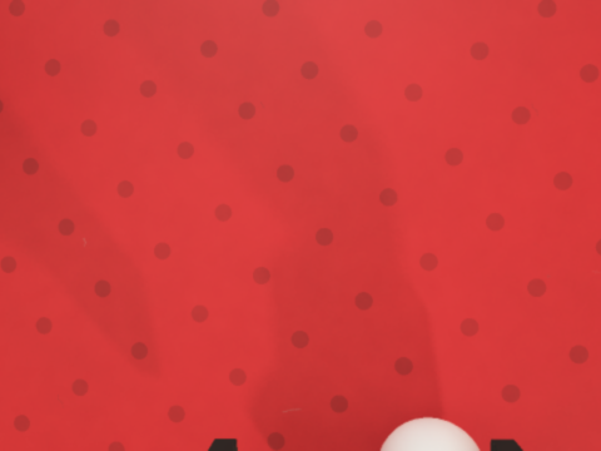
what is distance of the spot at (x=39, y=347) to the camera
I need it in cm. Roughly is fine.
19
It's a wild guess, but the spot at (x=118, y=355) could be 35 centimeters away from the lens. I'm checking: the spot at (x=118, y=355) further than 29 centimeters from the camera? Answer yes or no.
No
